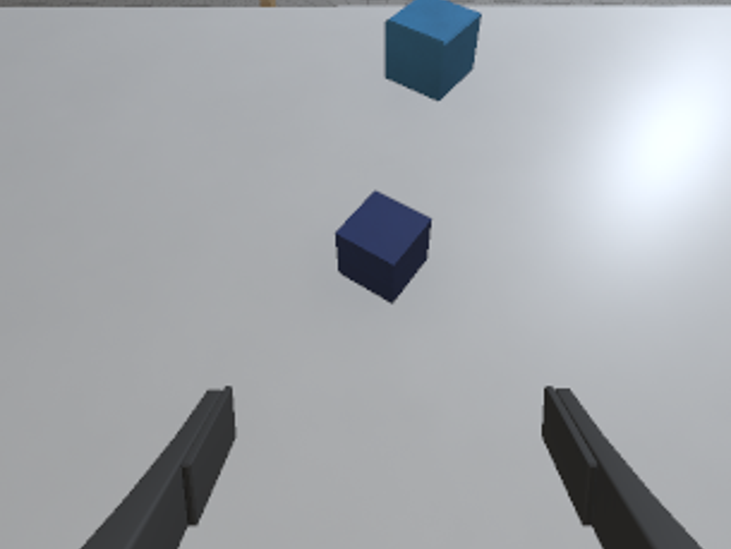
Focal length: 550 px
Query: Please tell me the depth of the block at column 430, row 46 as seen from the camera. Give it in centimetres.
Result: About 33 centimetres.
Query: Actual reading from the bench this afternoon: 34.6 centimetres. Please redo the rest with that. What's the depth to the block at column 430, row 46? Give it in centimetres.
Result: It's 34.6 centimetres, as stated.
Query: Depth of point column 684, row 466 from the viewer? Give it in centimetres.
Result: 23.7 centimetres from the camera.
